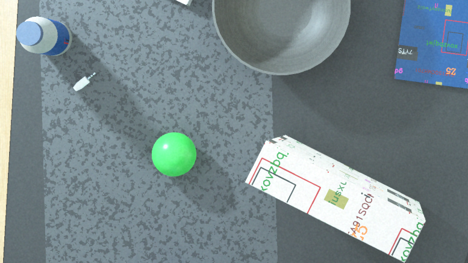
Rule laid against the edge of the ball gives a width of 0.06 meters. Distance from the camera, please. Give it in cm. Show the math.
True span = 6.0 cm, as given
Endpoints: (152, 154), (196, 154)
Apparent span = 196 - 152 = 44 px
Focal length ≈ 1410 px
Depth = focal length · true span / apparent span = 1410 · 6.0 / 44 = 192.3 cm
